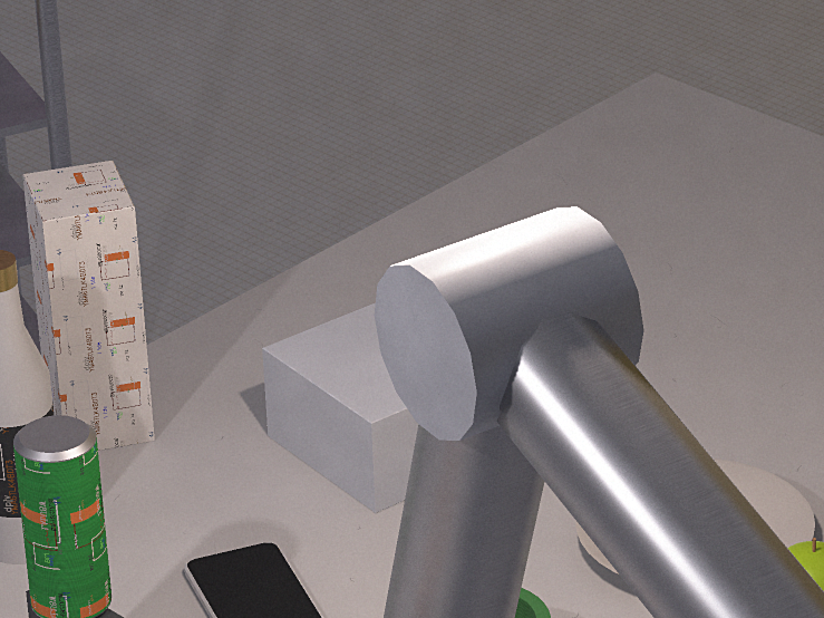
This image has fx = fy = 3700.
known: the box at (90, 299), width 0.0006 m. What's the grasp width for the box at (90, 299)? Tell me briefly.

Roughly 0.08 m. The 0.0006 m figure must have the wrong number or unit.

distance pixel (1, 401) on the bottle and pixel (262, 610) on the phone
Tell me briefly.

About 0.23 m.

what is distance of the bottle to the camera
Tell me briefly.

It's 2.56 m away.

